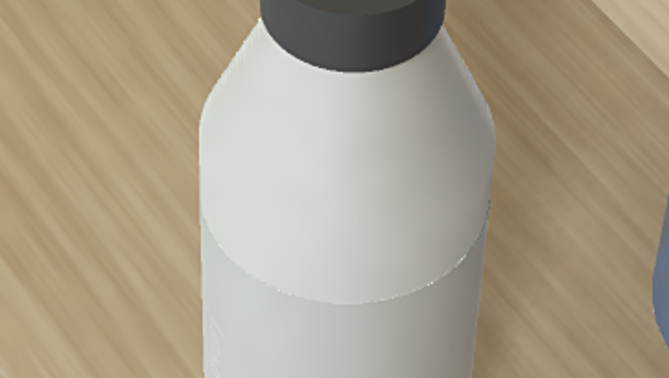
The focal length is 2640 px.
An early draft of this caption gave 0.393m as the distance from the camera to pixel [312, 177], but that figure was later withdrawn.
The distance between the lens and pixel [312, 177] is 0.429m.
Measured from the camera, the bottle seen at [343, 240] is 0.433m away.
